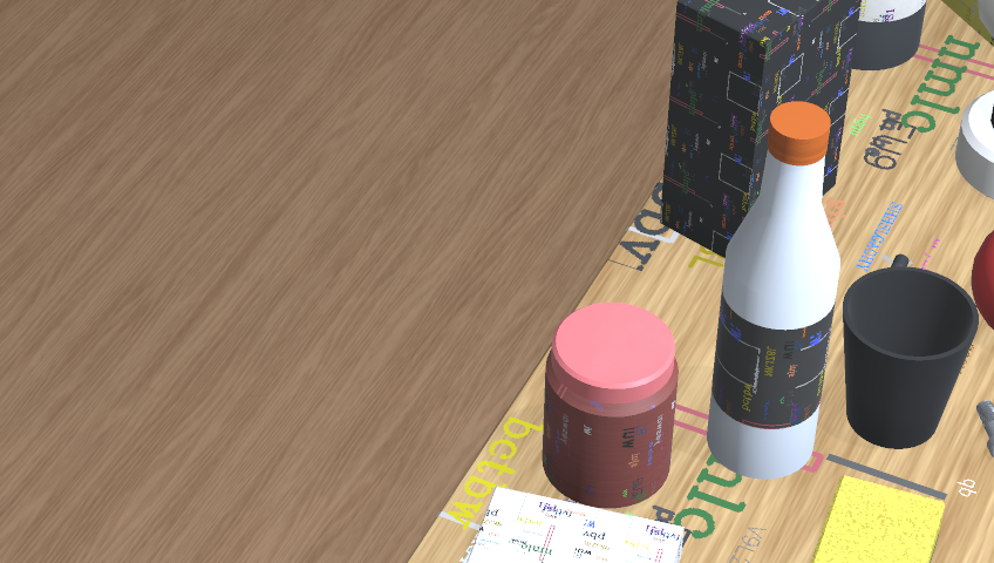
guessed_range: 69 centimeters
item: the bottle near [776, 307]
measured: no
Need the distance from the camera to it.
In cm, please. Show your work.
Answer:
Actual size: about 5.9 cm
Edge pixels: (722, 283), (835, 296)
Size in pixels = sqrt((835 - 722)^2 + (296 - 283)^2) = 114 px
Focal length: about 2450 px
Depth = focal length * actual size / size in pixels = 2450 * 5.9 / 114 = 126.8 cm
